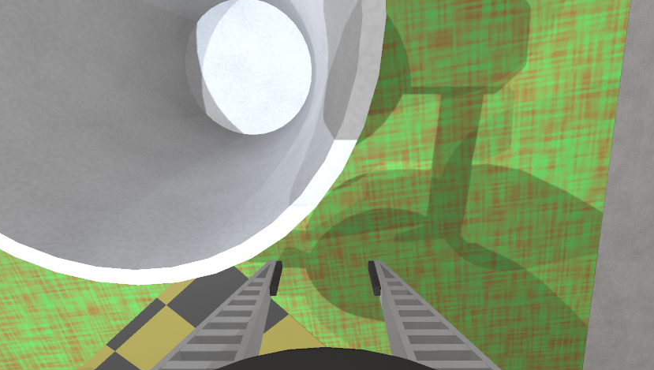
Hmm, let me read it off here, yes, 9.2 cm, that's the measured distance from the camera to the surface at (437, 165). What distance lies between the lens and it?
9.2 cm
